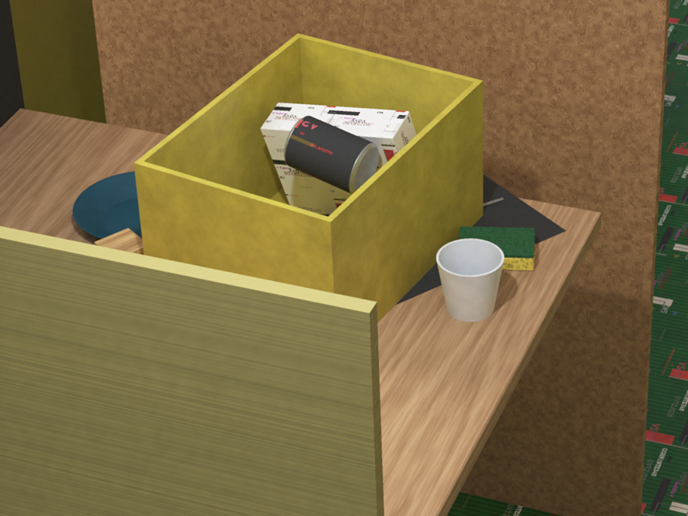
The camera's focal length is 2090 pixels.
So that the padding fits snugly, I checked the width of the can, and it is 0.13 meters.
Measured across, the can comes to 0.13 meters.
